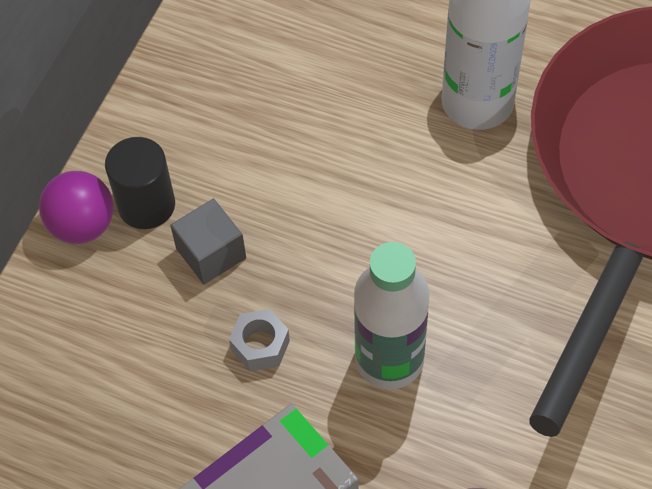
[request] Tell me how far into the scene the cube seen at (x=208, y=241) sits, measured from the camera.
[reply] 41.2 inches
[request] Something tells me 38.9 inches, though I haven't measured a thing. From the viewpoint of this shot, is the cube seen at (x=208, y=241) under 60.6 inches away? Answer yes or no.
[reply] Yes
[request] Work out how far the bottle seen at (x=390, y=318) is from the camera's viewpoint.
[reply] 36.6 inches
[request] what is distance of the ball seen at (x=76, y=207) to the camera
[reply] 41.3 inches
